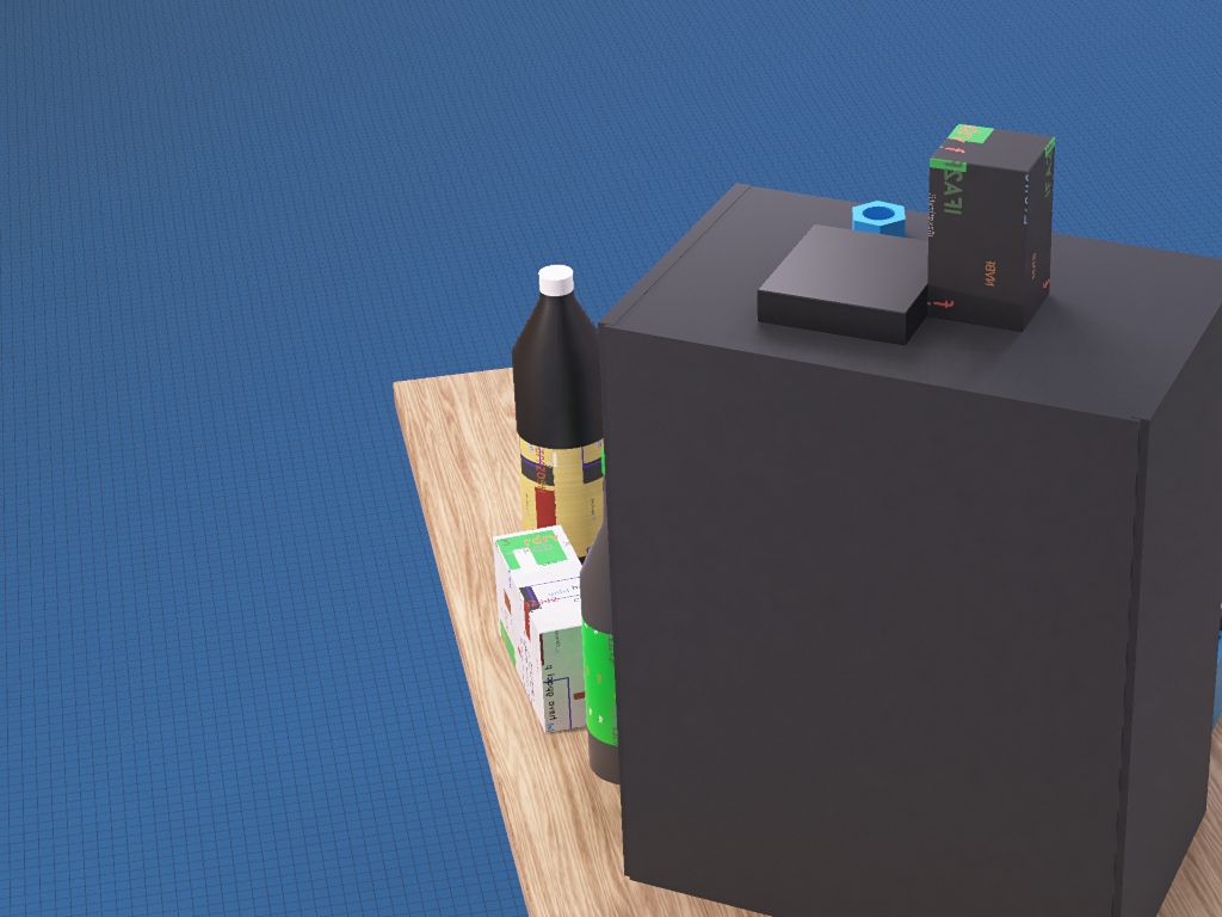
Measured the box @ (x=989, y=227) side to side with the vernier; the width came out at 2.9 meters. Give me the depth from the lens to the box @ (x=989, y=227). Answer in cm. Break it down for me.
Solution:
2.9 meters can't be right, so I'll go by the picture.
True span: about 8.8 cm
Opposite edges: (928, 225), (1050, 230)
Span in the image = sqrt((1050 - 928)^2 + (230 - 225)^2) = 122 px
Focal length: about 2930 px
Depth = focal length * true span / span in the image = 2930 * 8.8 / 122 = 211.3 cm
